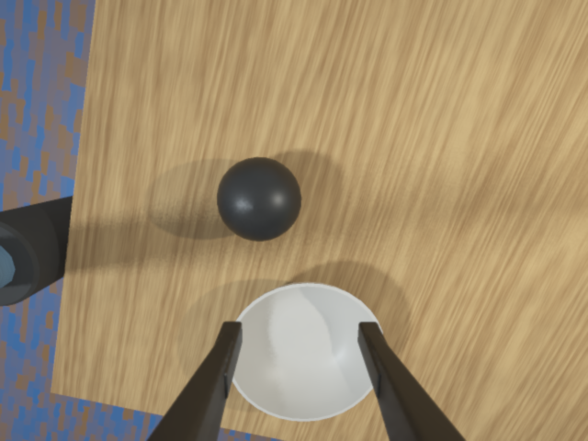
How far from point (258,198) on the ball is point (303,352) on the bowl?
approximately 19.8 cm
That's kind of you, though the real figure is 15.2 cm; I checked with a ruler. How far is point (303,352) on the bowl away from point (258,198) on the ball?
15.2 cm
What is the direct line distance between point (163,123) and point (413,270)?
approximately 21.9 cm
